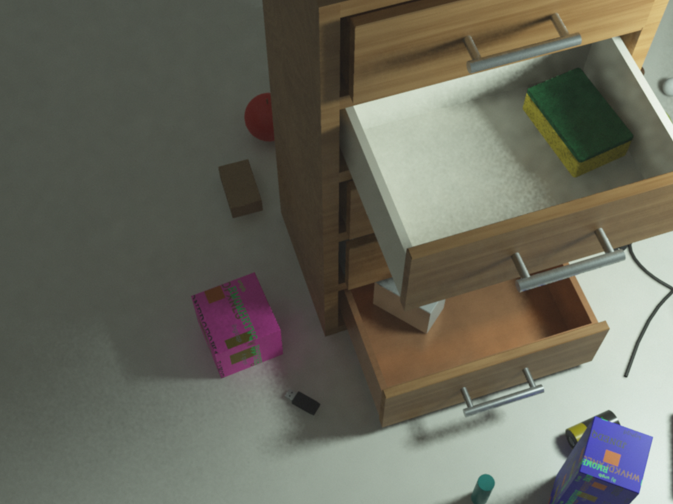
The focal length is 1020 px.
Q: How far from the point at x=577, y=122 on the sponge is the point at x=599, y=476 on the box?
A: Just about 36 cm.
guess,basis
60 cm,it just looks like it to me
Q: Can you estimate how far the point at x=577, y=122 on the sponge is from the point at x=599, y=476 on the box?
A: Straight line: 36 cm.
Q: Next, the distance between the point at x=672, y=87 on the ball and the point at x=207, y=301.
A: 77 cm
